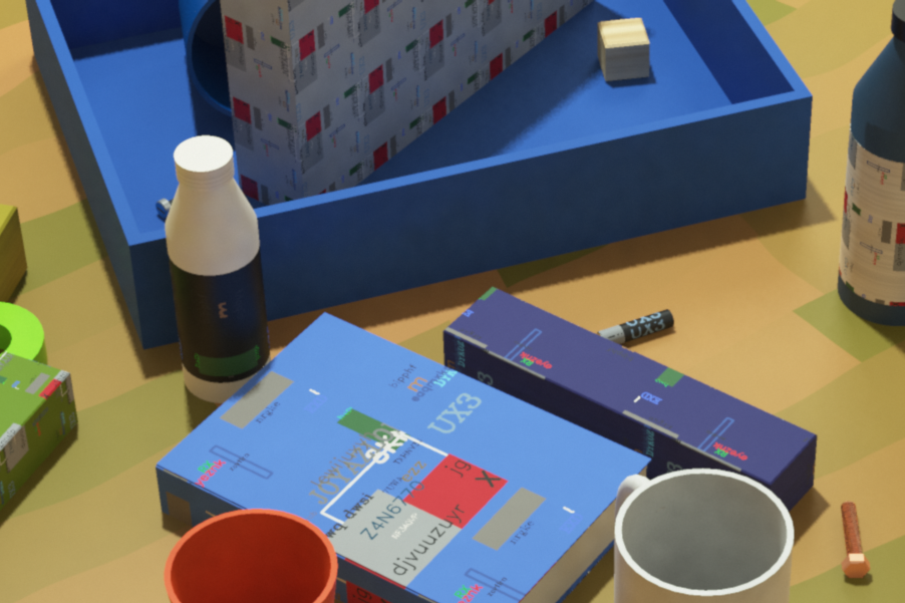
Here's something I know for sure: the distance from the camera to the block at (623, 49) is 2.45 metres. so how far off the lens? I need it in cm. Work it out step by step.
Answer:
Depth ≈ 245.0 cm (given)
So the depth is 245.0 cm.
